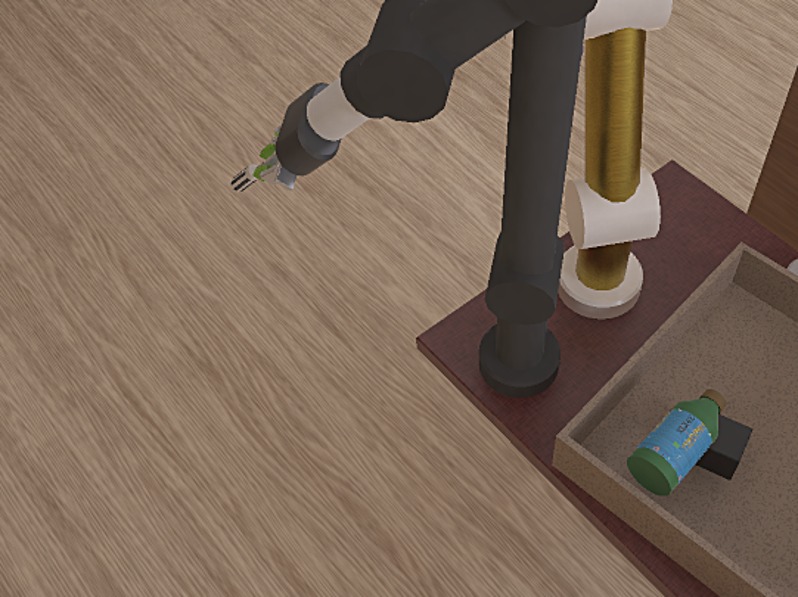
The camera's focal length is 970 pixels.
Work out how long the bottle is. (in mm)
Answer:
144 mm
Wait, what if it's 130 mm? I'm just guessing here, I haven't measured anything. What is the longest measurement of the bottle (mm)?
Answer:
144 mm
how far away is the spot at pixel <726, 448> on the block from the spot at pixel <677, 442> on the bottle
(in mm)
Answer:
93 mm
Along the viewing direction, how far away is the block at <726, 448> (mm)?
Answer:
1150 mm
